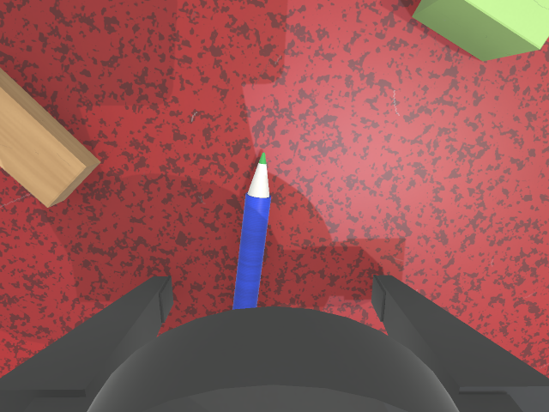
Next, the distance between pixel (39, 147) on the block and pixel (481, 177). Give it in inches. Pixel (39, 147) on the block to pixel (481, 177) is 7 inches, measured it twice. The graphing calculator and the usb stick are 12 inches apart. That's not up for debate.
7 inches
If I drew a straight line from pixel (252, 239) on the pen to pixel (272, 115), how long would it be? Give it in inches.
2 inches
